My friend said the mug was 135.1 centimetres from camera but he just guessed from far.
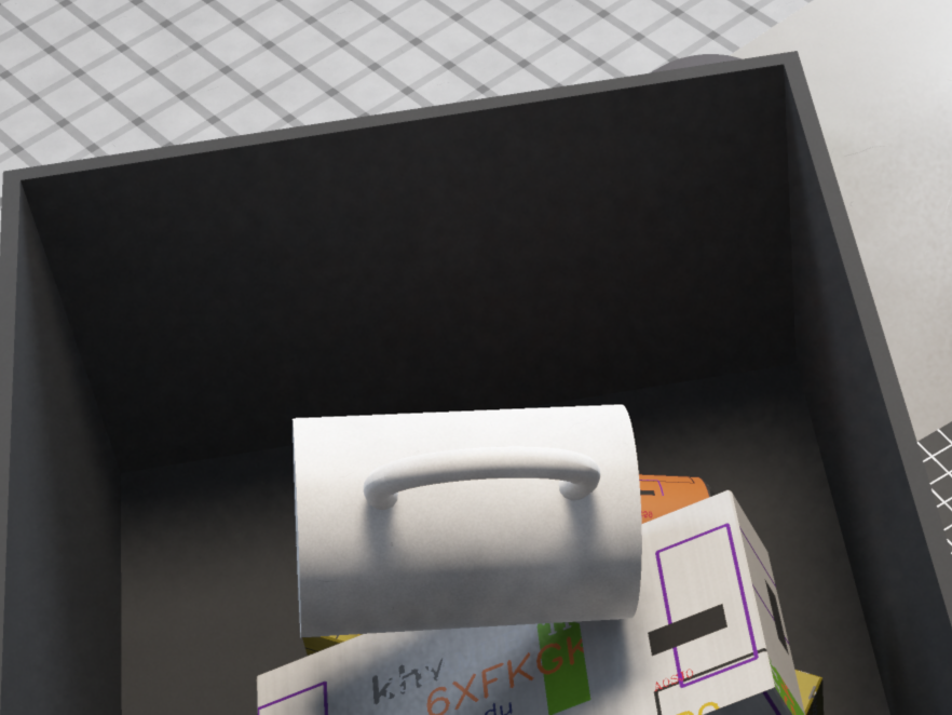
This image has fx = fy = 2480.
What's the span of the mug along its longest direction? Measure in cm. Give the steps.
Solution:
Distance ≈ 80.7 cm
Edge pixels: (296, 528), (640, 513)
Span in the image = √((640 - 296)² + (528 - 513)²) = 344 px
True span = distance × span in the image / focal length = 80.7 × 344 / 2480 = 11.2 cm
